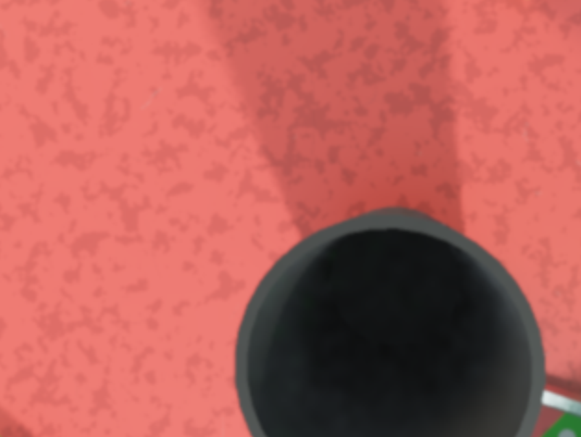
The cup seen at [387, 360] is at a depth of 0.302 m.
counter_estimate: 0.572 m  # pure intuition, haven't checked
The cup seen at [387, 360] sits 0.302 m from the camera.
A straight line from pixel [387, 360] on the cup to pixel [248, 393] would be 0.095 m long.
